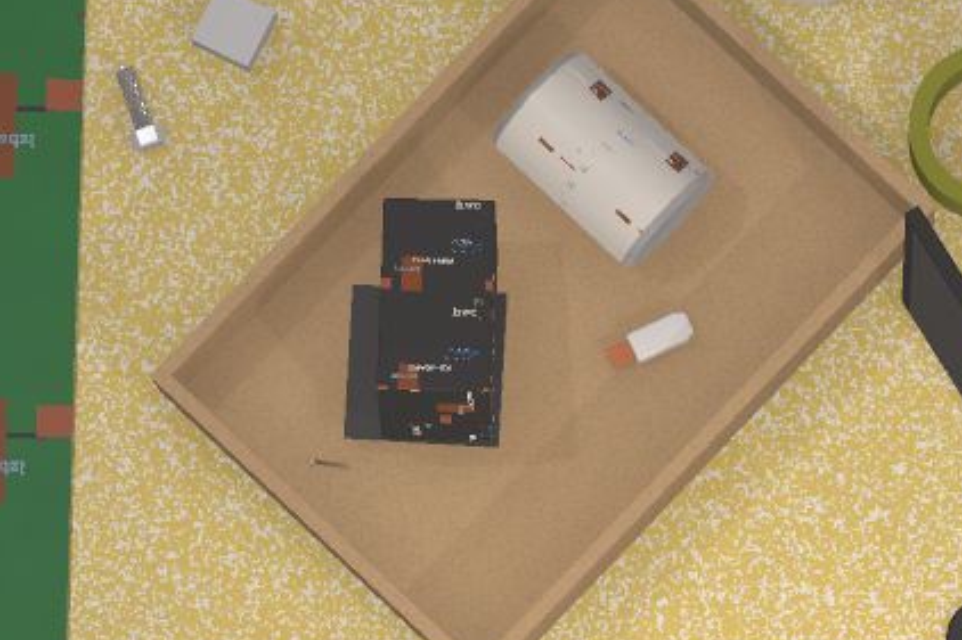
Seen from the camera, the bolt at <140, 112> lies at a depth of 451 centimeters.
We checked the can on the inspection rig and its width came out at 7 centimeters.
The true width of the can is 7 centimeters.
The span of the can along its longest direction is 11 centimeters.
